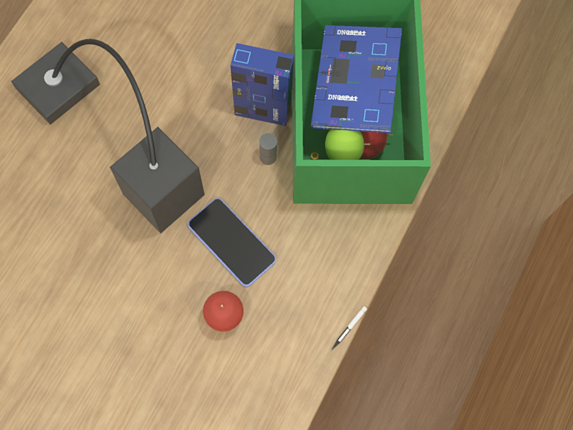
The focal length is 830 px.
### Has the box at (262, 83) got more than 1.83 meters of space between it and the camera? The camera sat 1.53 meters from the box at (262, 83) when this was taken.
no

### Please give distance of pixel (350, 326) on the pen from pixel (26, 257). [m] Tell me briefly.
0.63 meters

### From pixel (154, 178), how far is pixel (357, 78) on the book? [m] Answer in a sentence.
I get 0.41 meters.

